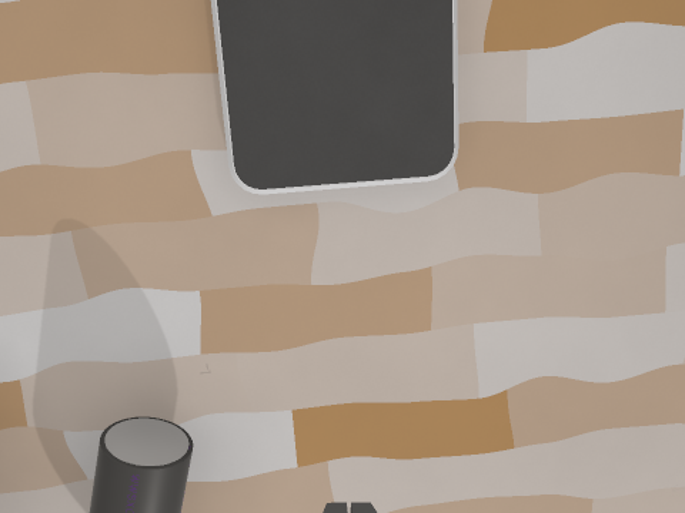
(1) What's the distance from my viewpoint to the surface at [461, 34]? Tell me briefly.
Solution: Approximately 20.5 cm.
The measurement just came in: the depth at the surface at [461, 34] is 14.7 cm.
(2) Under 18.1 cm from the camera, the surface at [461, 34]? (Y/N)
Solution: Y
